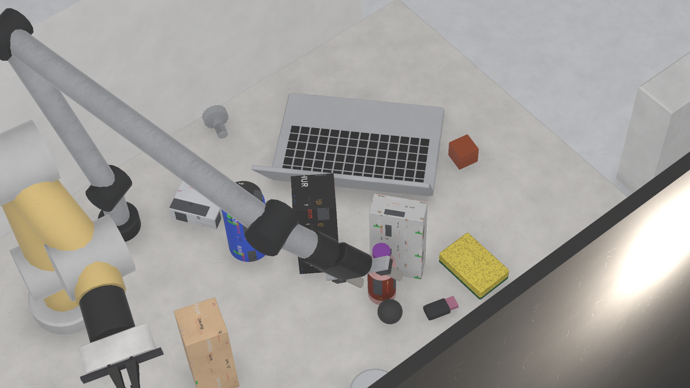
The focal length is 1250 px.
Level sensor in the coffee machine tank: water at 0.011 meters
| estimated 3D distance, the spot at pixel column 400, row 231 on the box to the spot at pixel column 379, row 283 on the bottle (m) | 0.1 |
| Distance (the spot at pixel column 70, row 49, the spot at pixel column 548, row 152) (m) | 0.9 |
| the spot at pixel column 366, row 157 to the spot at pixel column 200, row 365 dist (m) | 0.56 |
